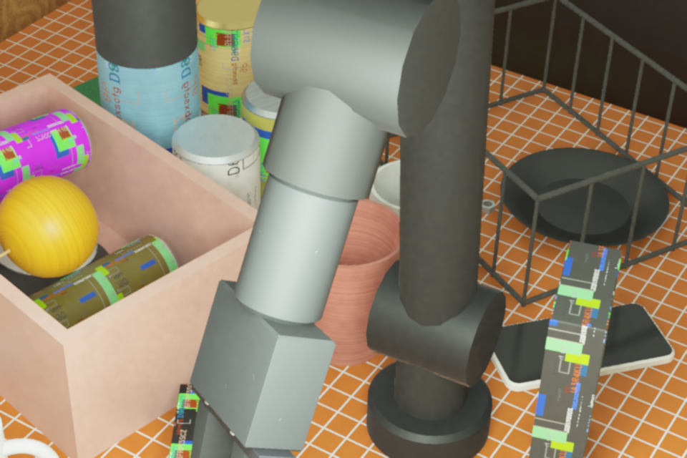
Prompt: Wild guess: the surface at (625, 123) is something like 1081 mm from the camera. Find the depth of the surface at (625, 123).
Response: 1416 mm

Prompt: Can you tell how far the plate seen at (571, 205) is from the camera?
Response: 1296 mm

